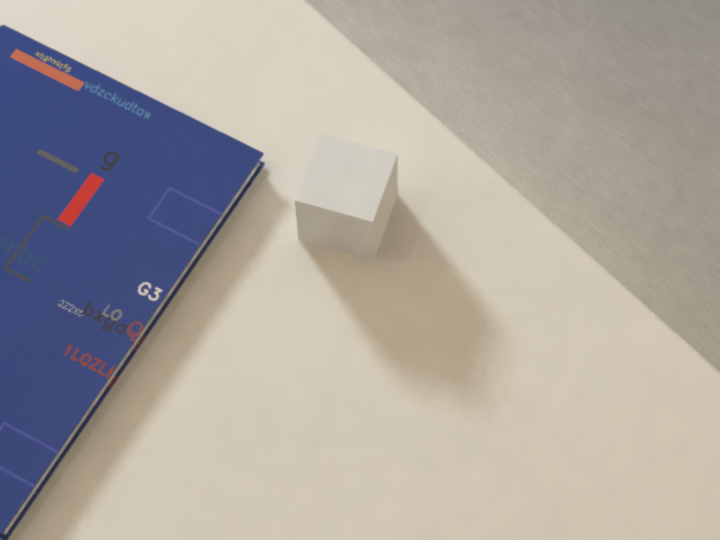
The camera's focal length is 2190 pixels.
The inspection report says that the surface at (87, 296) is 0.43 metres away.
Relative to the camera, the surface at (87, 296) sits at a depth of 0.43 metres.
